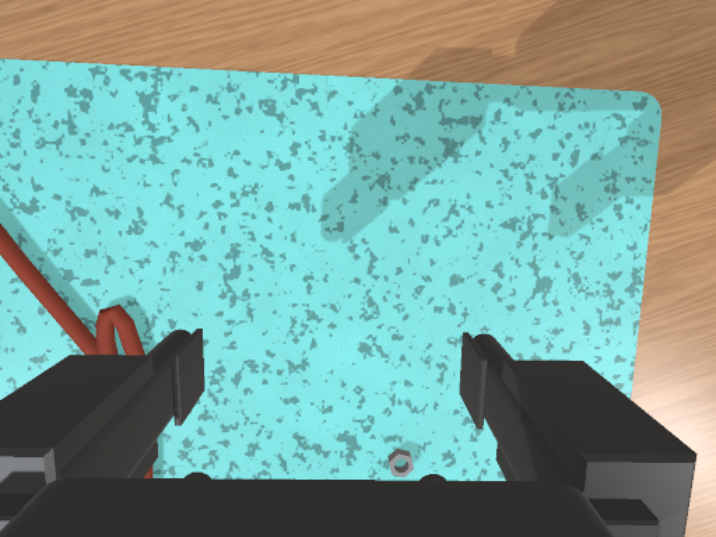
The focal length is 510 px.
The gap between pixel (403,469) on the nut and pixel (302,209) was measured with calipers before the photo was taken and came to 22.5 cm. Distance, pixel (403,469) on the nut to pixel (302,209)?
22.5 cm.

